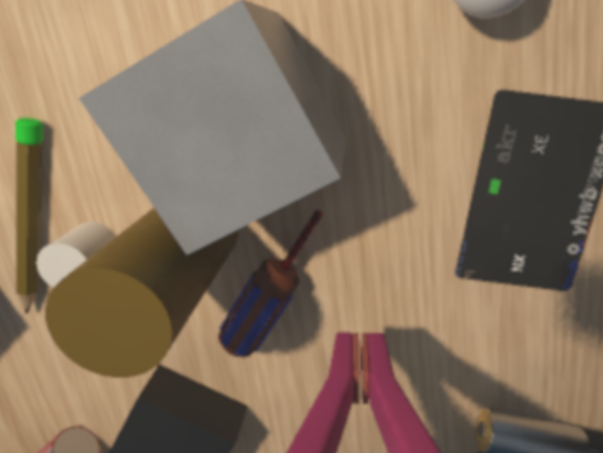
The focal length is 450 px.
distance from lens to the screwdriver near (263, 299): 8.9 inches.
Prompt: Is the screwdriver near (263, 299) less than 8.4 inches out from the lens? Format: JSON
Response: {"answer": false}

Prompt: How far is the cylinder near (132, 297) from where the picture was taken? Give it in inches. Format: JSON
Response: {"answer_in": 6.1}

